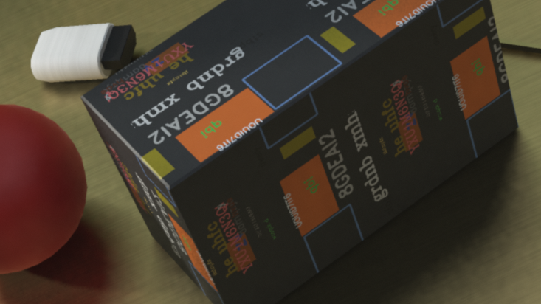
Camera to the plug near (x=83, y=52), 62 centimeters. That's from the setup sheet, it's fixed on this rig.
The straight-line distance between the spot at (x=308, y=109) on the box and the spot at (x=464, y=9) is 6.3 centimeters.
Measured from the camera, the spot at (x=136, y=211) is 57 centimeters away.
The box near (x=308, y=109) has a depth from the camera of 48.1 centimeters.
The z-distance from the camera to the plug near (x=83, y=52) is 62 centimeters.
